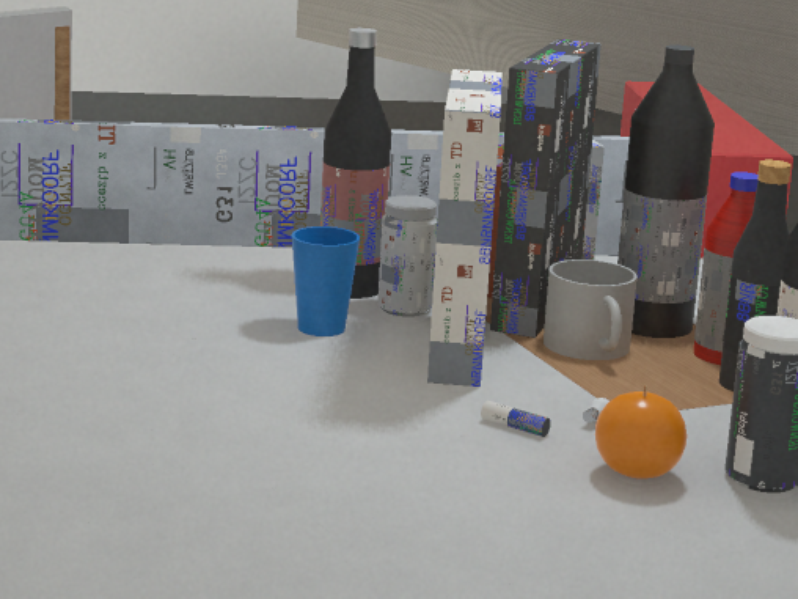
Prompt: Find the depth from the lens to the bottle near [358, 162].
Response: approx. 1.95 metres

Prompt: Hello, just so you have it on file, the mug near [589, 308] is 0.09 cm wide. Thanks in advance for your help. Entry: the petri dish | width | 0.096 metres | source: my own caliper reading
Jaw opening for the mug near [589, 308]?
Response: It looks closer to 0.09 metres, so I'd double-check that 0.09 cm.

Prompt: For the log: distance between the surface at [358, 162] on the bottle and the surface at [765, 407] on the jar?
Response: approx. 0.6 metres

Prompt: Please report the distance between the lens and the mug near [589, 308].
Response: approx. 1.82 metres

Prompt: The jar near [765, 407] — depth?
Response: approx. 1.5 metres

